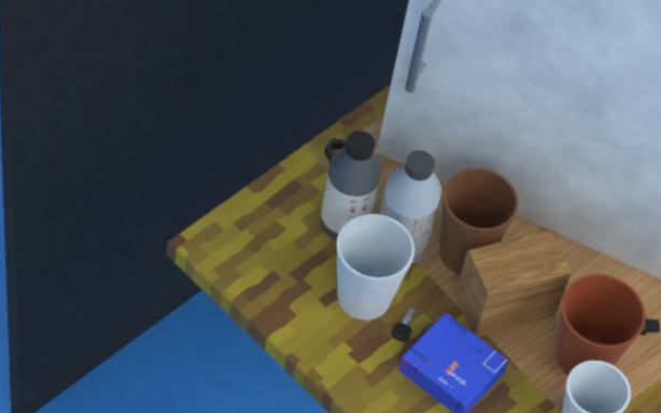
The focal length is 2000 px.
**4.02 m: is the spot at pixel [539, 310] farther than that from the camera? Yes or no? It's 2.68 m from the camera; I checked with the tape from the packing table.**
no

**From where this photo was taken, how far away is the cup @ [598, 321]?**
approximately 2.68 m

